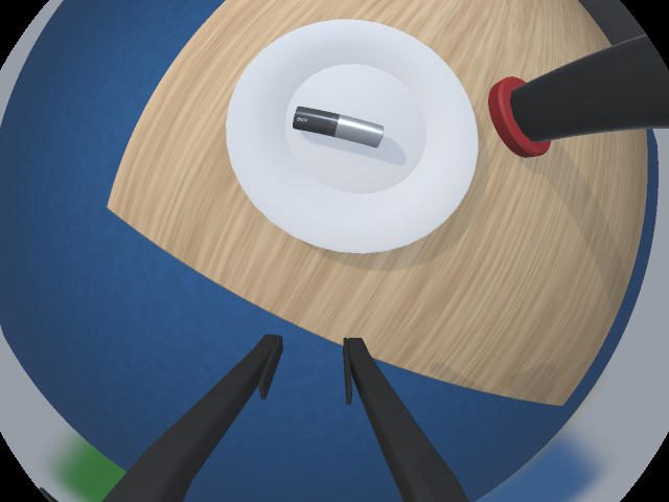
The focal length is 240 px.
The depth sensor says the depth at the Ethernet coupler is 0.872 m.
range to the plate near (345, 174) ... 0.175 m
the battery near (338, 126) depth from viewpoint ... 0.151 m
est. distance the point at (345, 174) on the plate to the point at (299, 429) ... 1.402 m
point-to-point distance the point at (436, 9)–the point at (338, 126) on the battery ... 0.21 m
